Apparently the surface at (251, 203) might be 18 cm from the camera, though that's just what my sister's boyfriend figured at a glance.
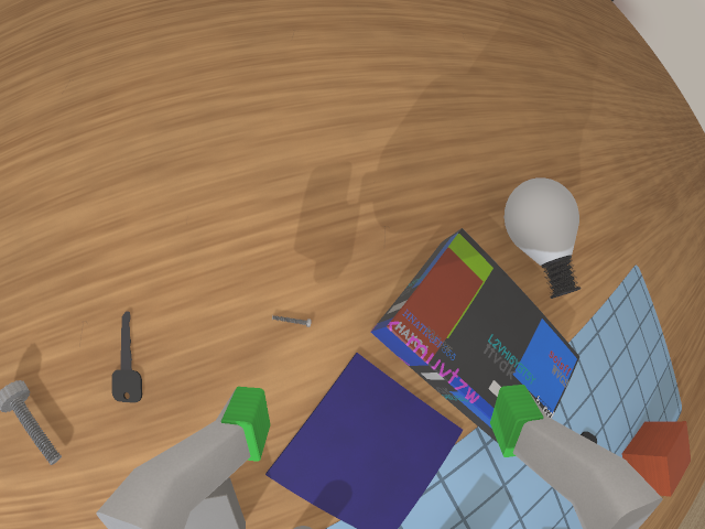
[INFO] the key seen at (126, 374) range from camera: 16.3 cm
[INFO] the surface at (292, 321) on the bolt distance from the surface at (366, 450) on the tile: 8.7 cm
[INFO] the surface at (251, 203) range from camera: 21.4 cm
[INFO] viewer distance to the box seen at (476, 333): 19.9 cm
